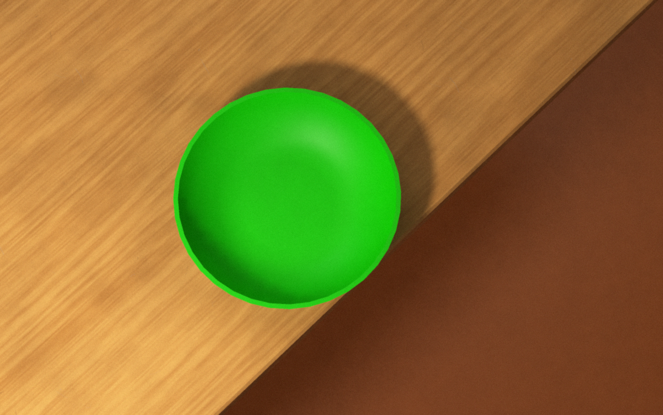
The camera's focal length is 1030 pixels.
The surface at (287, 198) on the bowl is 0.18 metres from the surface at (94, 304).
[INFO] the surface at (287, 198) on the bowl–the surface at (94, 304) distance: 0.18 metres
